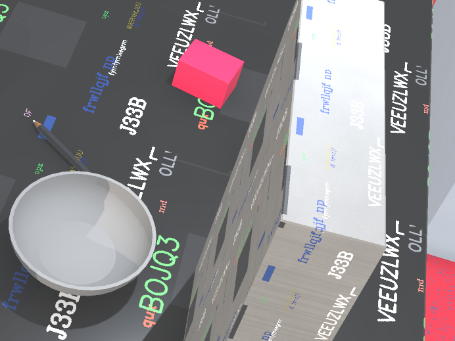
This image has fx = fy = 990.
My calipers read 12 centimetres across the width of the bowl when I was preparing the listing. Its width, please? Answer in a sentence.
The width of the bowl is 12 centimetres.
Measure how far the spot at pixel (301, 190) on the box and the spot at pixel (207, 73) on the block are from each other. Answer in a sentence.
A straight line from the spot at pixel (301, 190) on the box to the spot at pixel (207, 73) on the block would be 48.1 centimetres long.
